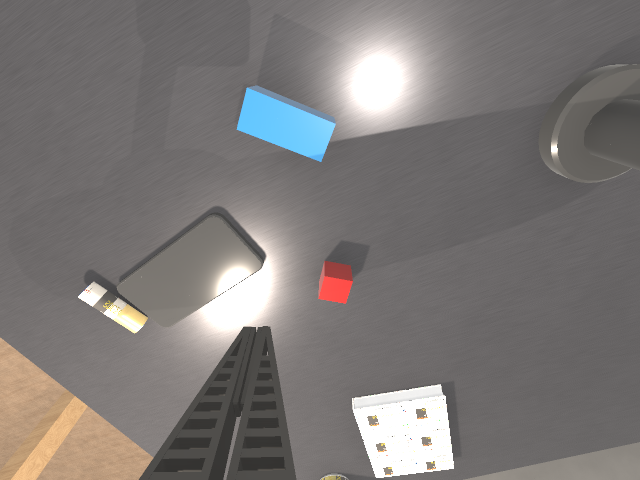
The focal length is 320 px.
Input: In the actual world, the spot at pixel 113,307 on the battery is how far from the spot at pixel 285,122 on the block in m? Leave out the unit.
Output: 0.279
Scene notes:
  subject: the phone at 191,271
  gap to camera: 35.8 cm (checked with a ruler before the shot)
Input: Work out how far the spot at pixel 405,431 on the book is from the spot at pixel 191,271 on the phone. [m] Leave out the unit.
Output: 0.392
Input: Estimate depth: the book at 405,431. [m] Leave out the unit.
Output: 0.478
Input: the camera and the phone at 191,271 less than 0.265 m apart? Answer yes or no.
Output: No.
